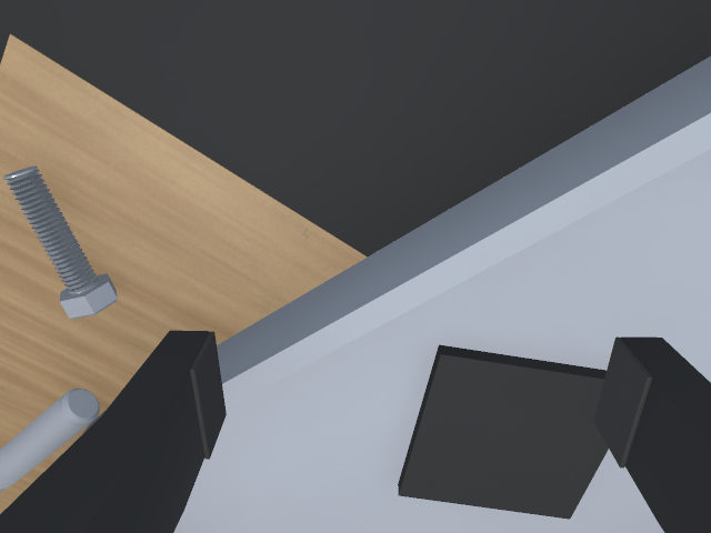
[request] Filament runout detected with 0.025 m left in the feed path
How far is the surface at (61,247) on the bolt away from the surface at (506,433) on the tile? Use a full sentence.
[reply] Measured in 3D, the distance from the surface at (61,247) on the bolt to the surface at (506,433) on the tile is 0.134 m.
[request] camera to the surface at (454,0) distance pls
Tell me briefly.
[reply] The surface at (454,0) is at a depth of 0.107 m.
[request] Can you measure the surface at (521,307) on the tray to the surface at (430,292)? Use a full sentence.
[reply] The 3D distance between the surface at (521,307) on the tray and the surface at (430,292) comes to 0.039 m.
